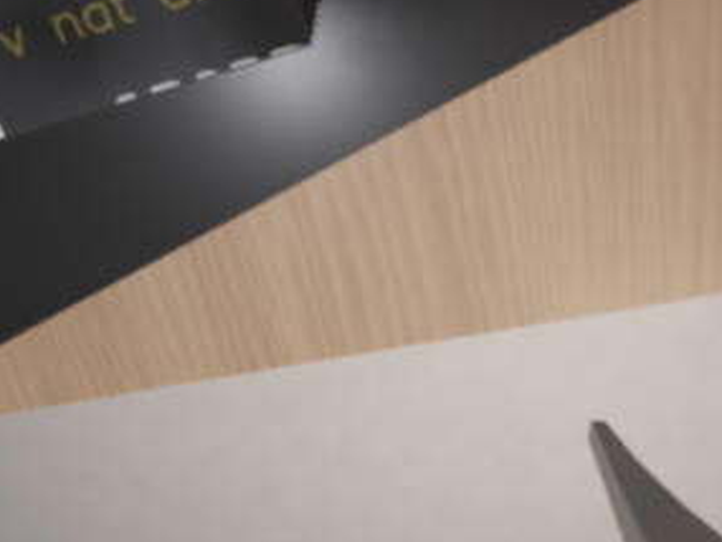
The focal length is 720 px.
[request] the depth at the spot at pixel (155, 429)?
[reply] 1483 mm
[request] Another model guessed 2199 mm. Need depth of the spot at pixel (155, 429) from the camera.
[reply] 1483 mm
